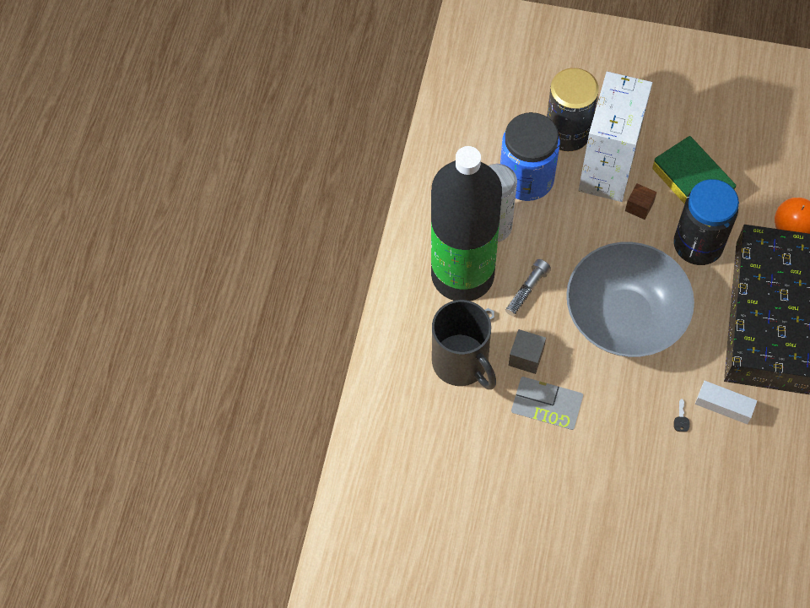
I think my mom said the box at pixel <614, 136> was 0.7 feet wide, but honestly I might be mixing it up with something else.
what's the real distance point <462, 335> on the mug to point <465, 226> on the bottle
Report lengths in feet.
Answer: 0.7
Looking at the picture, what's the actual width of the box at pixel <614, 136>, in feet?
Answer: 0.2
